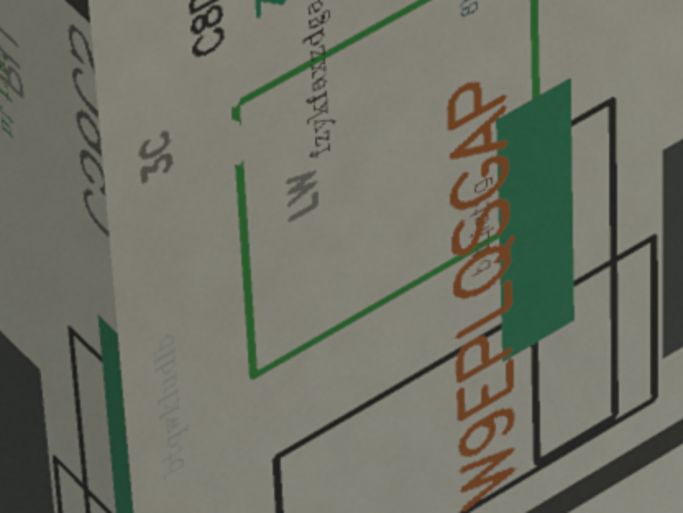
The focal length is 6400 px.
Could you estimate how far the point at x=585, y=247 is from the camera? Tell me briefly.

Around 0.753 m.

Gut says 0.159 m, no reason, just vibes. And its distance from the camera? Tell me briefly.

Close to 0.753 m.

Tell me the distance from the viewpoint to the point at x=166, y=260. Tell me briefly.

0.704 m from the camera.

